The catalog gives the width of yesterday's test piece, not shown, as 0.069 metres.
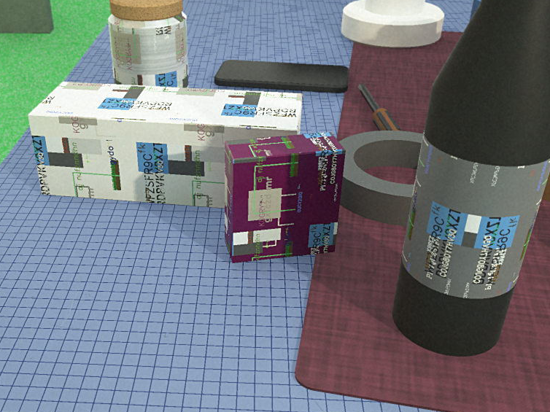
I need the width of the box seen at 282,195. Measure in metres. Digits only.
0.074

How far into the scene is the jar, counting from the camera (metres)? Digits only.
0.59

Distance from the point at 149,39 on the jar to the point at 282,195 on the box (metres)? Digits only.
0.263

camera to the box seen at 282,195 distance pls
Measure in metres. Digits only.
0.401

